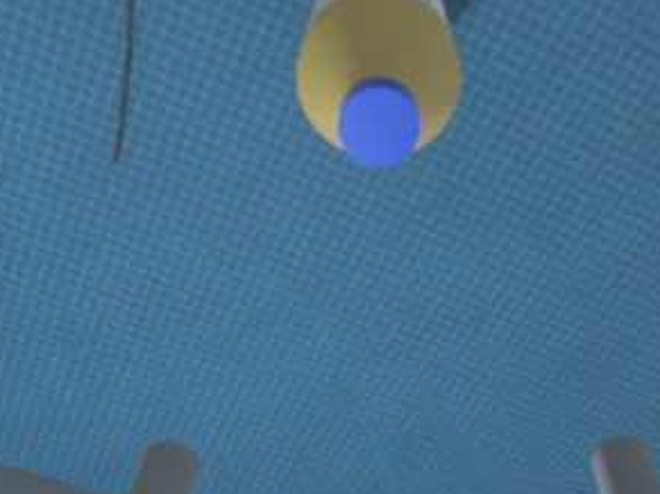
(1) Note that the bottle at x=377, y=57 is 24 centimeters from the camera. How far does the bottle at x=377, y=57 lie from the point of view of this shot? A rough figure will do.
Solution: 24 centimeters
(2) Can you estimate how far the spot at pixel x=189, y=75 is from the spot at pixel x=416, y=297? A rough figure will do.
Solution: approx. 16 centimeters
